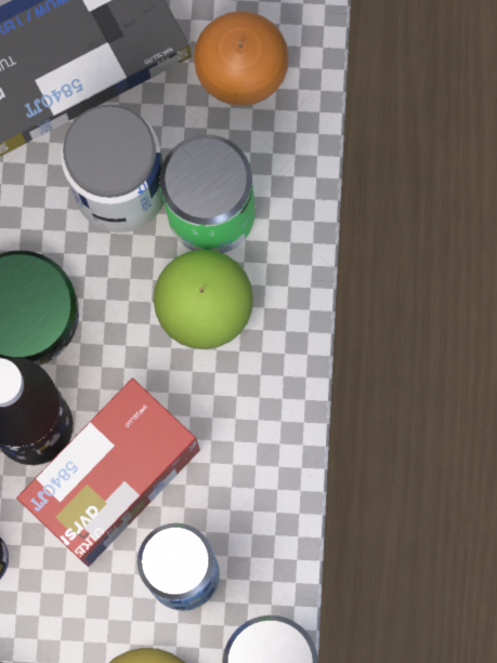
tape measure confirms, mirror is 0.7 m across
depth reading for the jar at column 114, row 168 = 1.89 m.
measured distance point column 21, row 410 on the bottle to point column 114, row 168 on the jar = 0.19 m.
